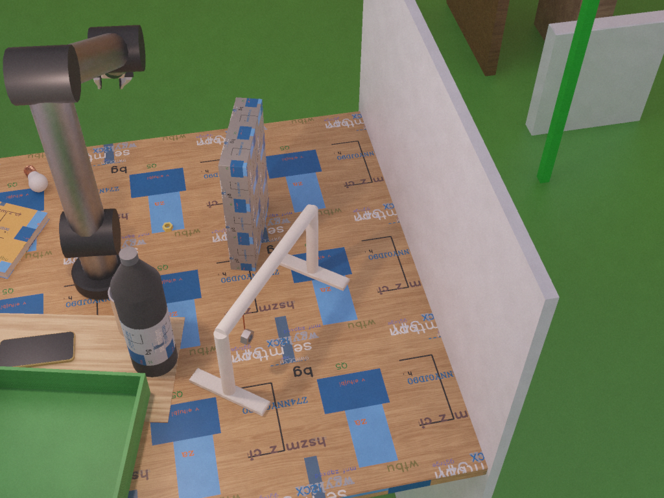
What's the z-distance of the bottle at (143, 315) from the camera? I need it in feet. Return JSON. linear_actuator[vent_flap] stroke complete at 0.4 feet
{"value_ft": 4.9}

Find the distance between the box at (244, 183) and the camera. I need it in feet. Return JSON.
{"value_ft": 5.3}

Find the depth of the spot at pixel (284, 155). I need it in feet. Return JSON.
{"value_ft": 6.8}

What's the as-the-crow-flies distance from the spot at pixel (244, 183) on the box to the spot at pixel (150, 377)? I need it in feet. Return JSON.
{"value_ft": 1.4}

